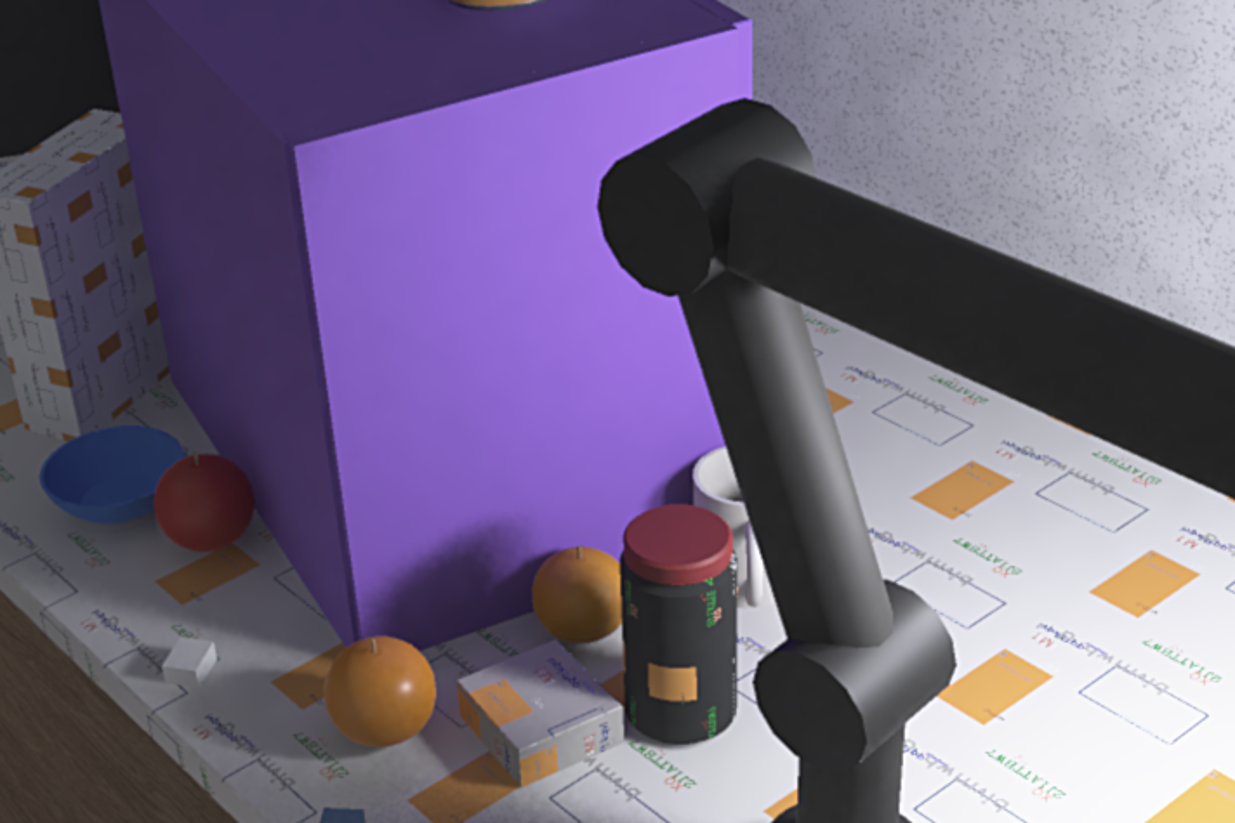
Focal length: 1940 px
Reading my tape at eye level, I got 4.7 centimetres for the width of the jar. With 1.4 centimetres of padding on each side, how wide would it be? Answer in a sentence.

It works out to 7.5 centimetres.

